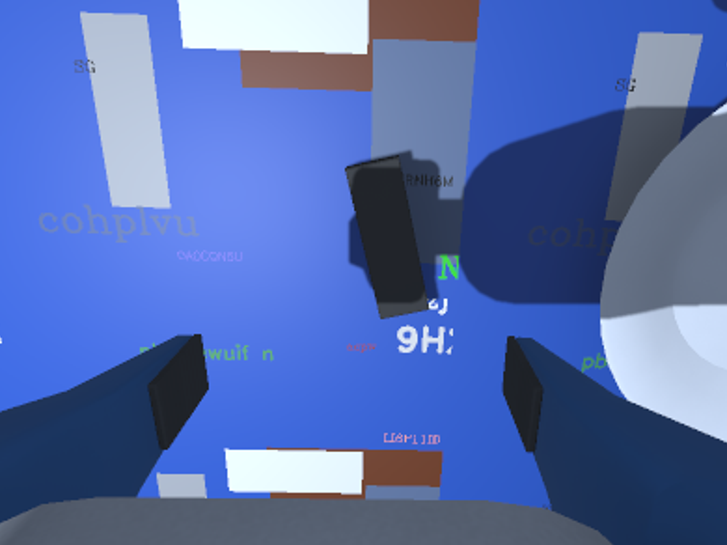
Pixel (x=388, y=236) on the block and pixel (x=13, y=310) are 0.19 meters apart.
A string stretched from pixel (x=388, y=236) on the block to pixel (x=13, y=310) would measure 0.19 meters.
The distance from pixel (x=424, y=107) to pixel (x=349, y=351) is 0.122 meters.
